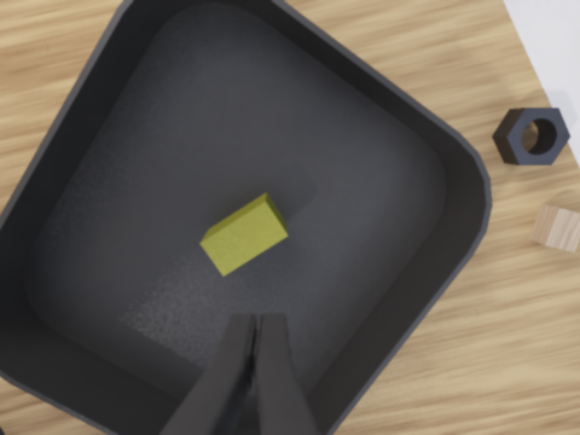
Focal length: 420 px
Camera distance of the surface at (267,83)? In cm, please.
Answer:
28.2 centimeters.
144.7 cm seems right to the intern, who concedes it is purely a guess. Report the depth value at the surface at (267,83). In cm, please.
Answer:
28.2 centimeters.
